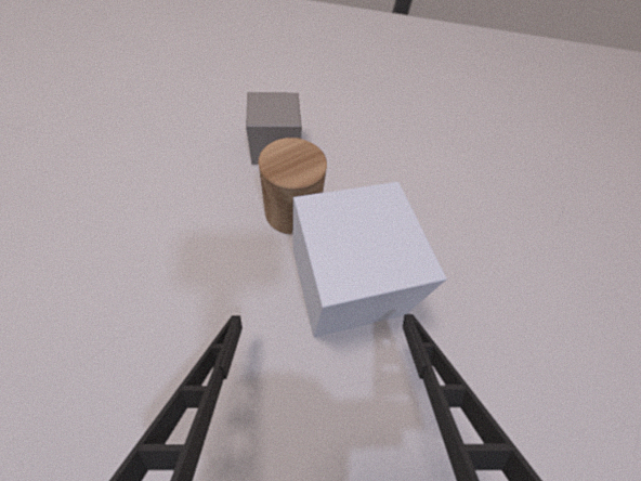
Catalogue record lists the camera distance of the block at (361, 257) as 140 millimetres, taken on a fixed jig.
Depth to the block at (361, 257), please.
140 millimetres

